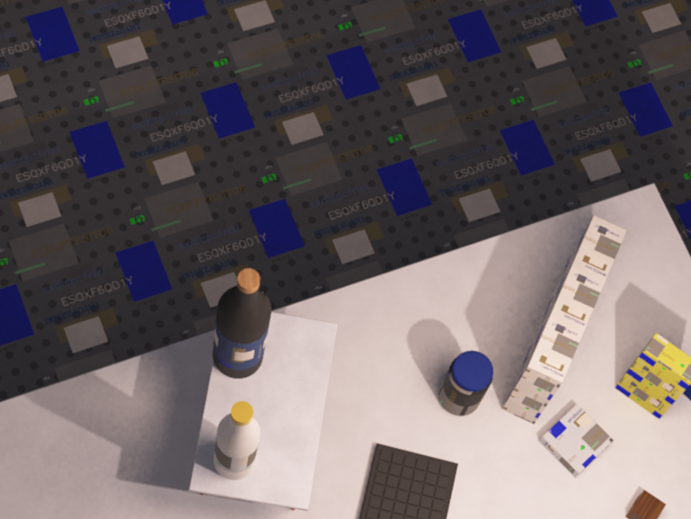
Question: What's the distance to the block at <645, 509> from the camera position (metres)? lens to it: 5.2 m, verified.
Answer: 5.2

